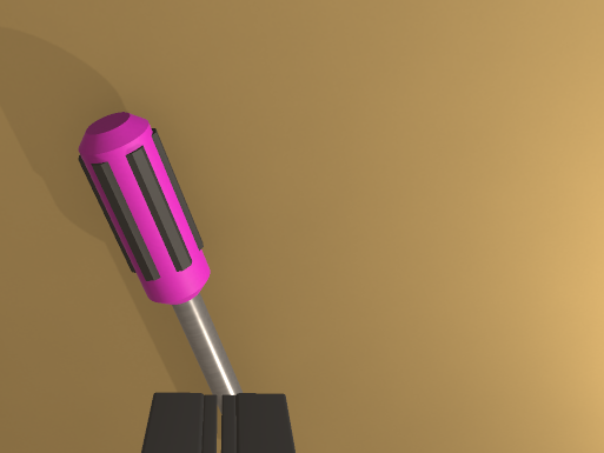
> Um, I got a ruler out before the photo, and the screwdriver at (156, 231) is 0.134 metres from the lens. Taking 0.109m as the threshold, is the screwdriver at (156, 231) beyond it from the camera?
yes
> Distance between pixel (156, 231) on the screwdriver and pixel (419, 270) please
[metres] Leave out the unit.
0.054
